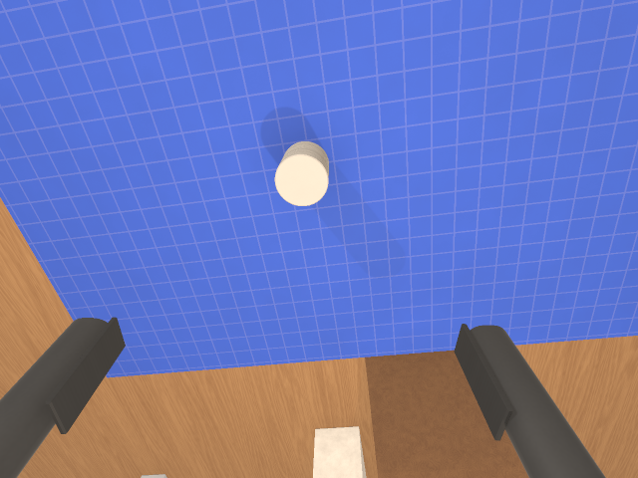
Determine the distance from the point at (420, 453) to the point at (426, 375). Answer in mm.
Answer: 314 millimetres
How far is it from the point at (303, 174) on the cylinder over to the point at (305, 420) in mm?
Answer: 1755 millimetres
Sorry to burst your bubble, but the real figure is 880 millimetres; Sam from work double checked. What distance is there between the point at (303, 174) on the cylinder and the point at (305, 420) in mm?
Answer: 880 millimetres
